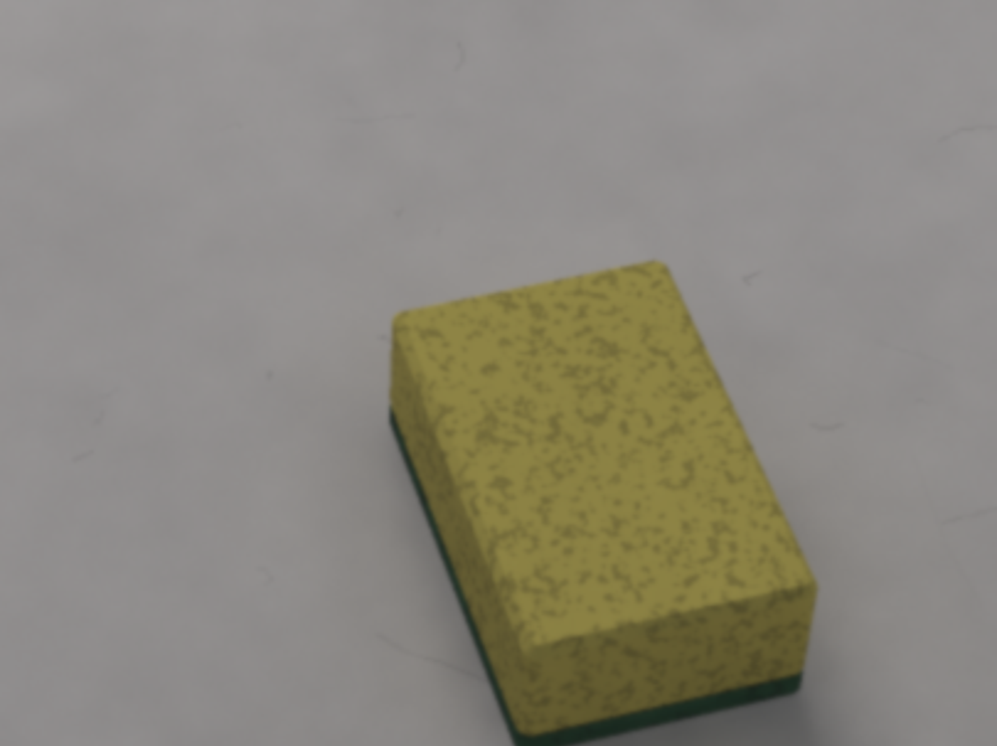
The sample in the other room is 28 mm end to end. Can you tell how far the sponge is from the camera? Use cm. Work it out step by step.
Physical span ~ 9.7 cm
Endpoints: (520, 289), (685, 716)
Span in the image = sqrt((685 - 520)**2 + (716 - 289)**2) = 458 px
Focal length ~ 3610 px
Distance = focal length * physical span / span in the image = 3610 * 9.7 / 458 = 76.5 cm
